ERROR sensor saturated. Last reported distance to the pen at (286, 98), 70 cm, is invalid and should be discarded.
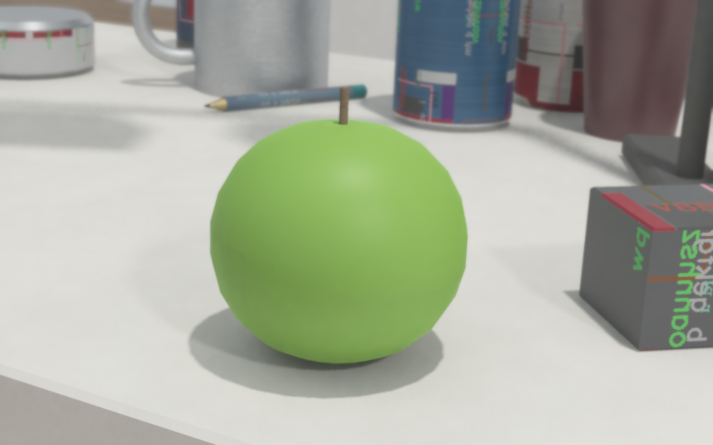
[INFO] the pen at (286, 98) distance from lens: 66 cm
